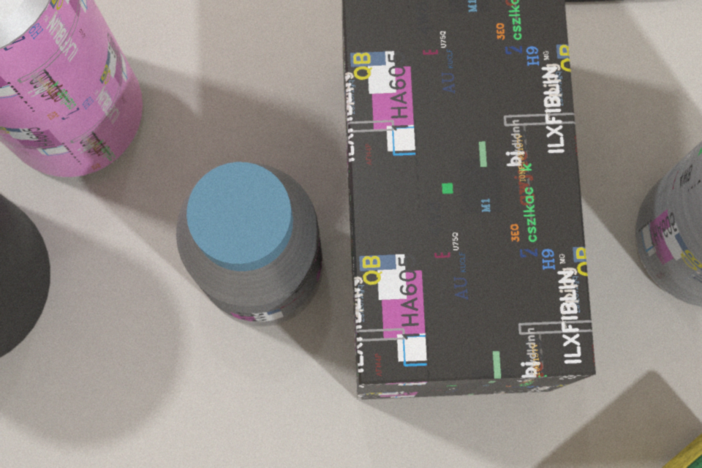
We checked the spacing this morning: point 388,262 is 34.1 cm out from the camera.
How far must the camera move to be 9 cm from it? It works out to 25.1 cm.
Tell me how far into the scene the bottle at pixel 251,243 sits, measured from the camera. 33.2 cm from the camera.
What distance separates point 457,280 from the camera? Depth: 34 cm.
